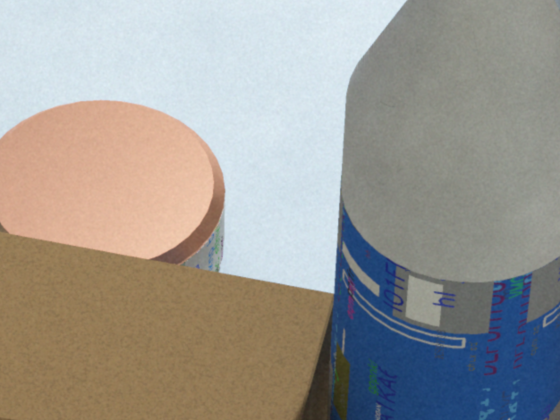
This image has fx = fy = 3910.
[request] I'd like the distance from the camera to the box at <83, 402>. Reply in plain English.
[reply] It's 1.228 metres away.
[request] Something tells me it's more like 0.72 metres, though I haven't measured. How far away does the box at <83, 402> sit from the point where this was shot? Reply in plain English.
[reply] The camera is 1.228 metres from the box at <83, 402>.
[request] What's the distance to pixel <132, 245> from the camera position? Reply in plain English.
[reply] About 1.312 metres.
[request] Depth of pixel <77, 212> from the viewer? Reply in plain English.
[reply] 1.321 metres, roughly.
